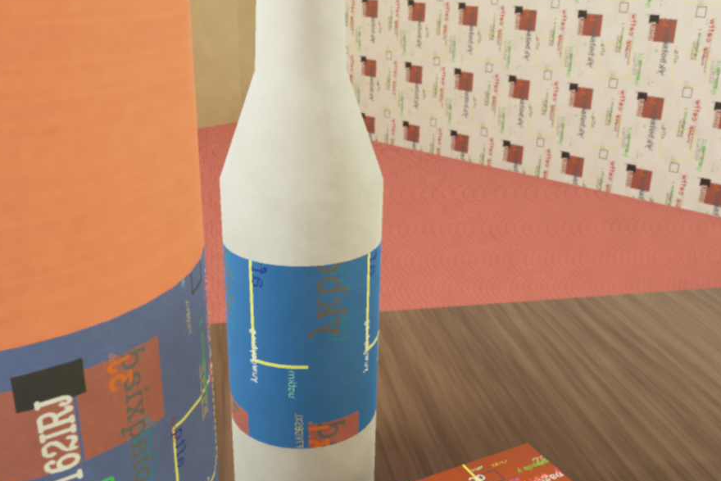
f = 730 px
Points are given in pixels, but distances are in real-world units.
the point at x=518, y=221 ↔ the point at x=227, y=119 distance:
203.7 centimetres.
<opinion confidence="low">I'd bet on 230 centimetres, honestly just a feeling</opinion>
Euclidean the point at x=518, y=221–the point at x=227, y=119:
203.7 centimetres.
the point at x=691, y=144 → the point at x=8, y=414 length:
292.1 centimetres.
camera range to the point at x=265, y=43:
24.4 centimetres.
